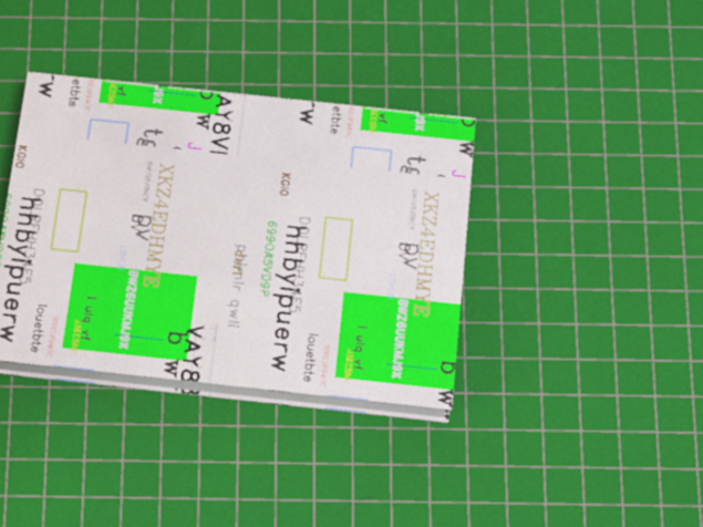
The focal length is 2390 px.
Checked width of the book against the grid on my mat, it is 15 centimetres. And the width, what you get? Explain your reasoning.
True size = 15.0 cm (your figure)
So the width is 15.0 cm.
